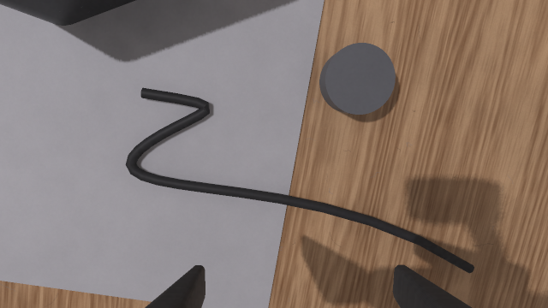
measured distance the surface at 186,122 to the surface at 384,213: 14.2 cm.
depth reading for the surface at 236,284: 21.7 cm.
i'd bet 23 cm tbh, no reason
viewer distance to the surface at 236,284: 21.7 cm.
